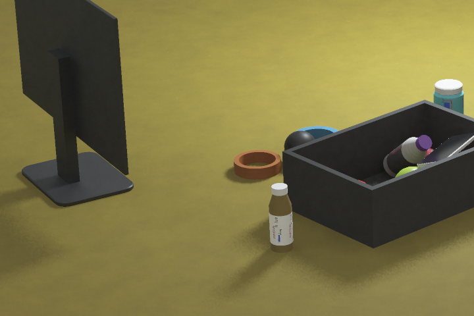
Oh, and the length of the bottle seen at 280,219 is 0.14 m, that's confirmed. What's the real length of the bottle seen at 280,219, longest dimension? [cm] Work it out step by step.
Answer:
Physical span ≈ 14.0 cm (given)
No estimate is needed, so the answer is 14.0 cm.
